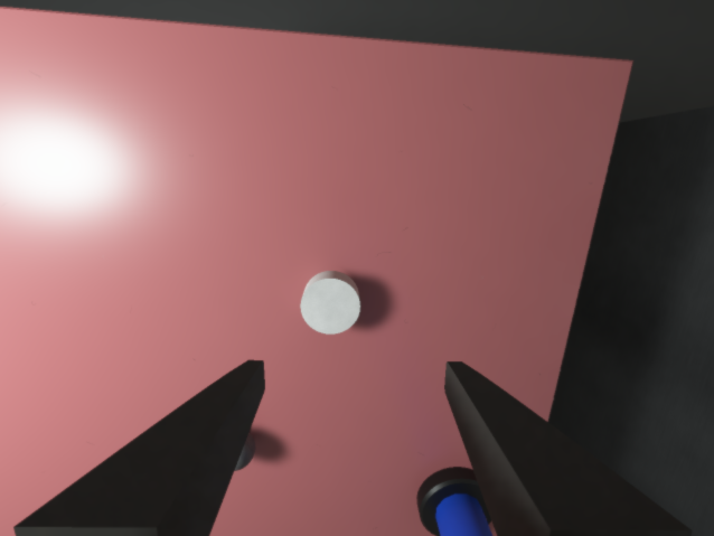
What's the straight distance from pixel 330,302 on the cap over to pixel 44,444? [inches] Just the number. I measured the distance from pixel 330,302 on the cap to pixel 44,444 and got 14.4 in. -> 14.4
